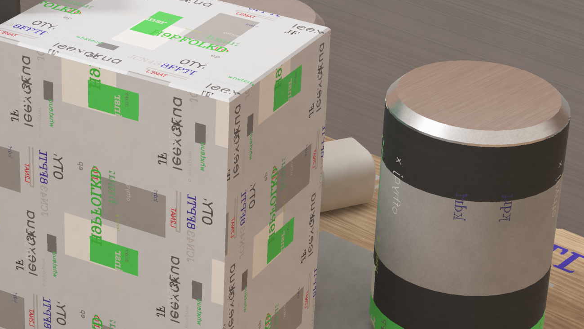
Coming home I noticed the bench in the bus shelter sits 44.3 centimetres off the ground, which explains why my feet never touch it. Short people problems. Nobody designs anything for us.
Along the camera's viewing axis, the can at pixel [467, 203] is 67.1 centimetres out.
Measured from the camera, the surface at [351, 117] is 115.4 centimetres away.
